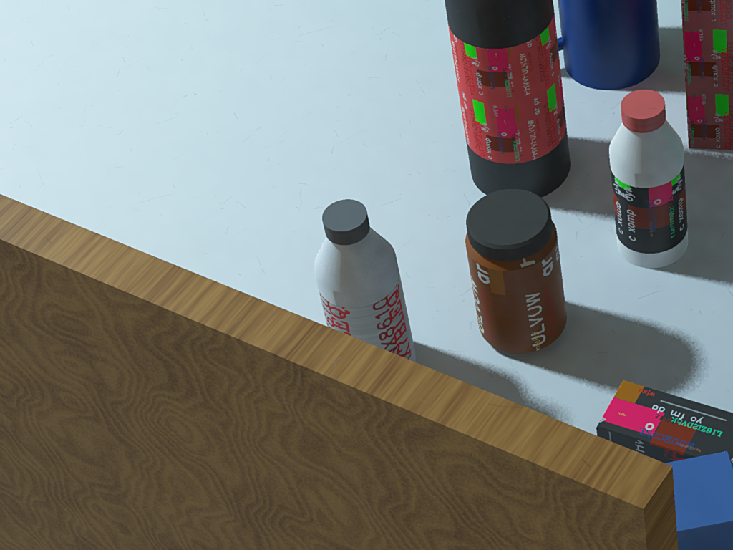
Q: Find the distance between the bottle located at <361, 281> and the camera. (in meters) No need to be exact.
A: 1.4 metres
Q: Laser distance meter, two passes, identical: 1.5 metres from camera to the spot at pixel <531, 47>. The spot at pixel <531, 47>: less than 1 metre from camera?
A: no
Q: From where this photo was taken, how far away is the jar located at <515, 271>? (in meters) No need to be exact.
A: 1.4 metres
